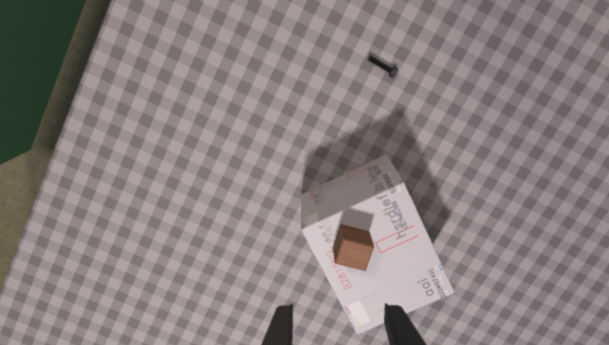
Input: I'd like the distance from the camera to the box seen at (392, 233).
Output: 431 mm
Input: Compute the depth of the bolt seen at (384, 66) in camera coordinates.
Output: 472 mm
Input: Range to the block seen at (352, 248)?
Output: 400 mm
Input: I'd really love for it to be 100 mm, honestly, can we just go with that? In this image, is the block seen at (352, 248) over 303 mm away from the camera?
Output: yes
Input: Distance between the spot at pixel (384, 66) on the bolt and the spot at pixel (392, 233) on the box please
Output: 155 mm
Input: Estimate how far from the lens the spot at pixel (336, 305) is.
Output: 552 mm
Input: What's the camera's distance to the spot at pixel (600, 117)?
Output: 494 mm
